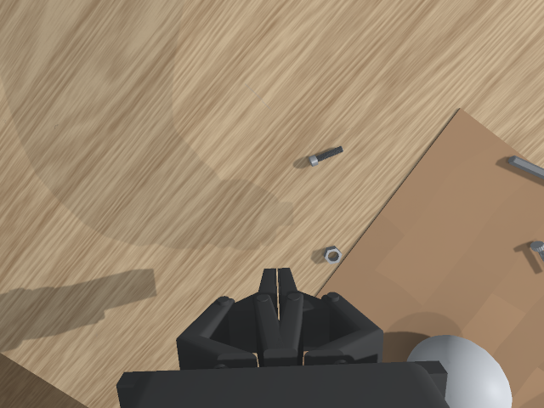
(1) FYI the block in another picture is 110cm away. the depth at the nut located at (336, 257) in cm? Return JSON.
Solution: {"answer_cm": 20.4}
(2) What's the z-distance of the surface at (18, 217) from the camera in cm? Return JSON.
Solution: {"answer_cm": 19.6}
